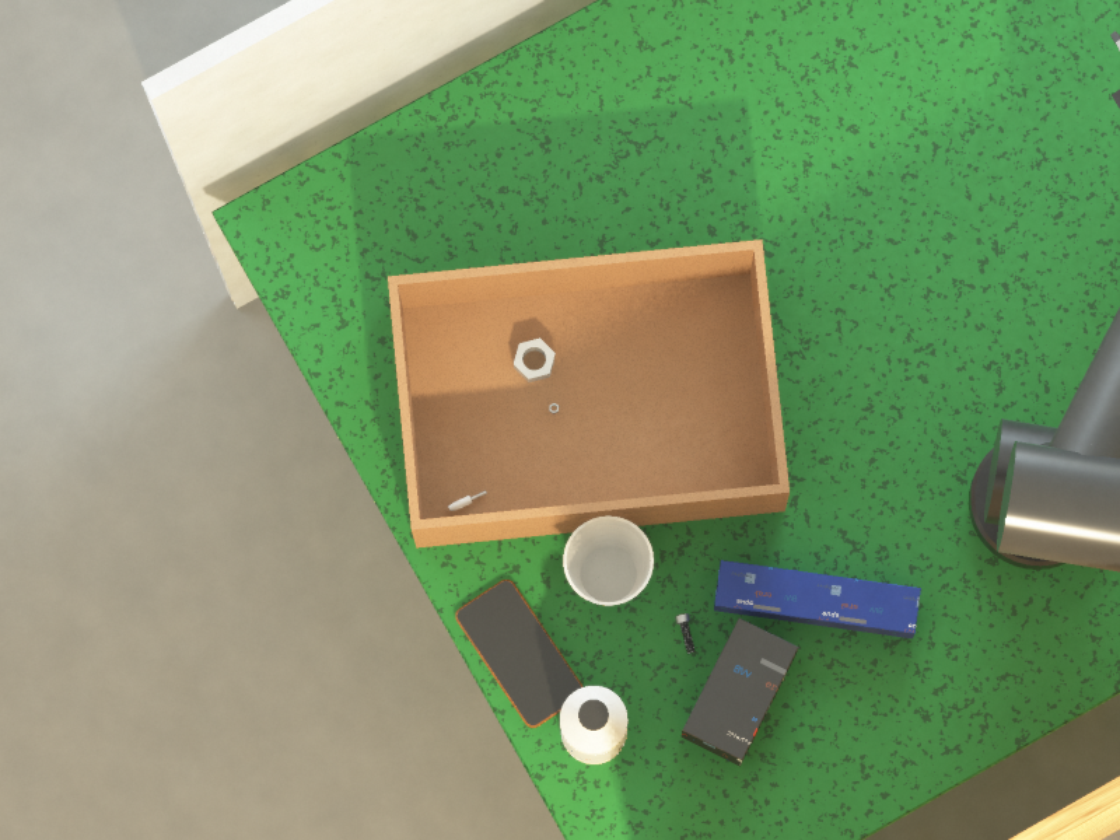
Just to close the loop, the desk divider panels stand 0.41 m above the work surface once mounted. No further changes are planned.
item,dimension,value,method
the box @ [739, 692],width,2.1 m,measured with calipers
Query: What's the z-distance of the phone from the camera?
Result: 4.41 m
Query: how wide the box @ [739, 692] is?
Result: That 2.1 m doesn't fit this picture. I'd estimate 0.07 m.
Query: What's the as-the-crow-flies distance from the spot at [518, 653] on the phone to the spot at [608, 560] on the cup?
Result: 0.13 m
